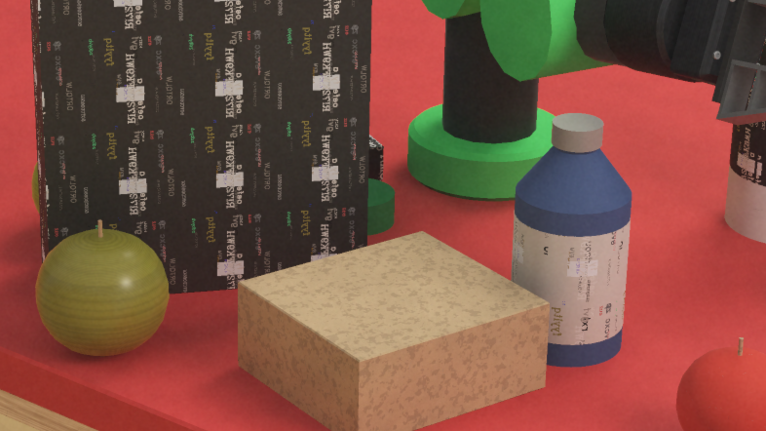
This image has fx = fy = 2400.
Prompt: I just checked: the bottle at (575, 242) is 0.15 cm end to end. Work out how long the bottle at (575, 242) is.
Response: 0.15 cm can't be right. It looks like about 0.15 m.

